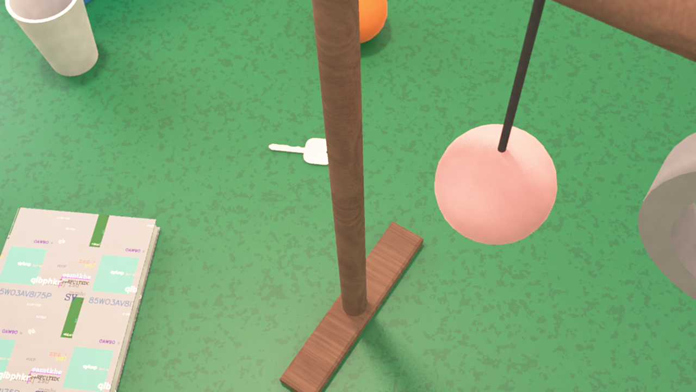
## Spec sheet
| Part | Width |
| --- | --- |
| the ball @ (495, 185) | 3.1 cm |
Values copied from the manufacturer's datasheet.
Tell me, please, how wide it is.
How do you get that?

Actual size = 3.1 cm (as stated)
So the width is 3.1 cm.
